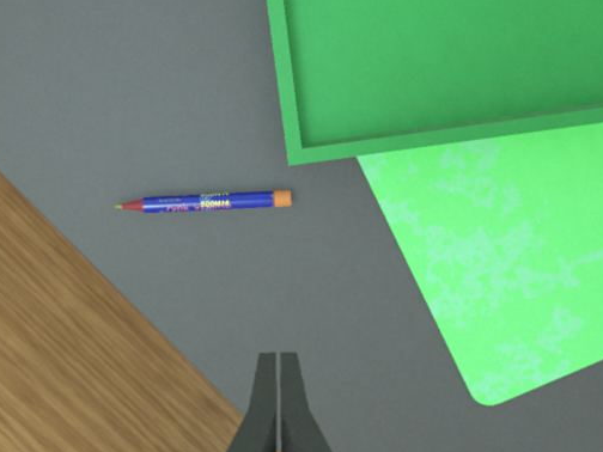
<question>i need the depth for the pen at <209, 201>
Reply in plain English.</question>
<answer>It's about 12.5 in away.</answer>
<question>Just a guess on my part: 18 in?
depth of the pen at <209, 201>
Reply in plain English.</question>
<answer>That's 12.5 in.</answer>
